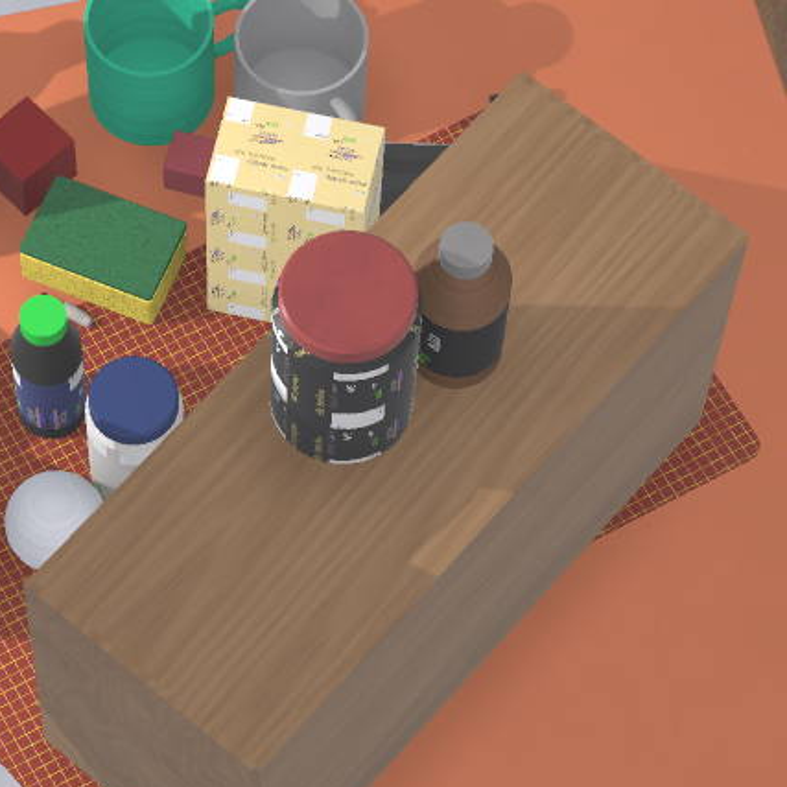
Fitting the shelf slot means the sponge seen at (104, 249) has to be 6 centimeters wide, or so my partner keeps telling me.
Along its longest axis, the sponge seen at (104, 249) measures 10 centimeters.
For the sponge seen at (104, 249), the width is 7 centimeters.
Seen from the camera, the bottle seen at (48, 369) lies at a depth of 229 centimeters.
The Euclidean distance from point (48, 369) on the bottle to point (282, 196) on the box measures 19 centimeters.
